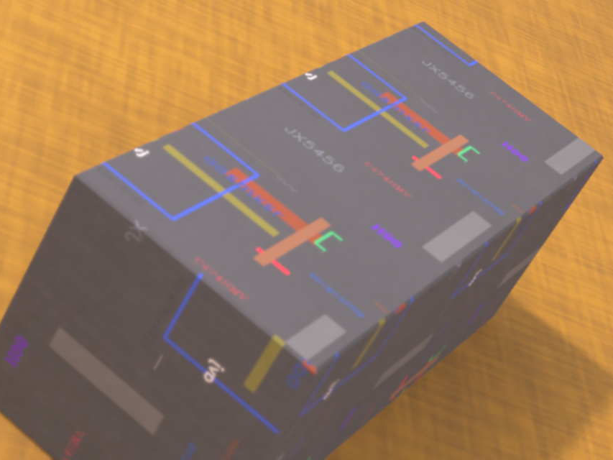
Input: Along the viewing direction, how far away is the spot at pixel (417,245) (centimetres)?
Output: approximately 47.1 cm
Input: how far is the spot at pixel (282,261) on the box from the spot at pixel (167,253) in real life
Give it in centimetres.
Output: approximately 3.3 cm
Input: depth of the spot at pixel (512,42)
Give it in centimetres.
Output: approximately 80.4 cm
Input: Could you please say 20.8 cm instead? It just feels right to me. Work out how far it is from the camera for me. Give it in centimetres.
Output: approximately 80.4 cm
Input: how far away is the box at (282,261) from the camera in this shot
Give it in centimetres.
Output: approximately 43.4 cm
